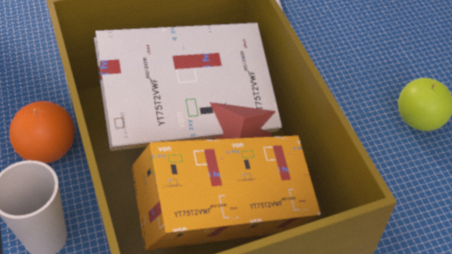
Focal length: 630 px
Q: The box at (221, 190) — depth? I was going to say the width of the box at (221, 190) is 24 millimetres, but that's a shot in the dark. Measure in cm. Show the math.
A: Physical size ≈ 10.3 cm
Endpoints: (219, 140), (232, 238)
Apparent size = √((232 − 219)² + (238 − 140)²) = 99 px
Distance from the camera = focal length × physical size ÷ apparent size = 630 × 10.3 ÷ 99 = 65.5 cm
